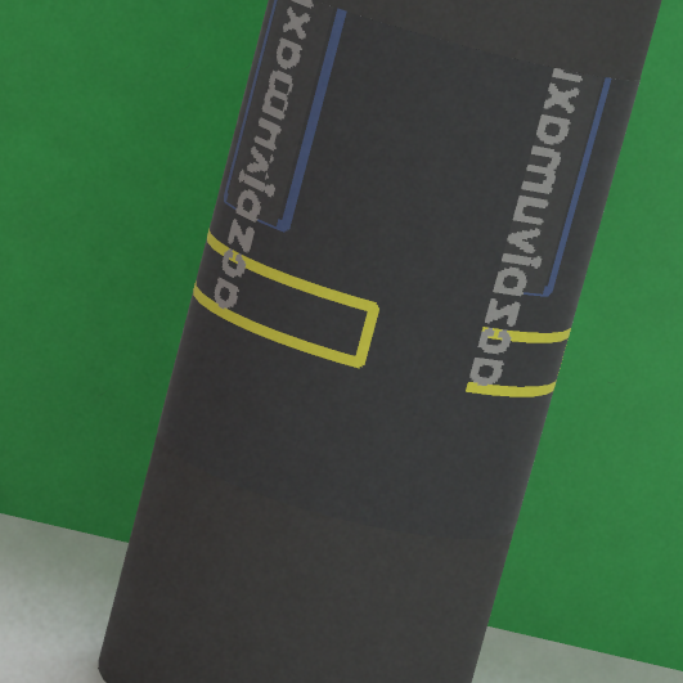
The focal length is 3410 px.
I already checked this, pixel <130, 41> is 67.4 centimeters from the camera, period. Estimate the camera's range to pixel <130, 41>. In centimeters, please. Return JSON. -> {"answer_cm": 67.4}
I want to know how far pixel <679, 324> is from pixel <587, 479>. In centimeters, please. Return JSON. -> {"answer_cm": 3.7}
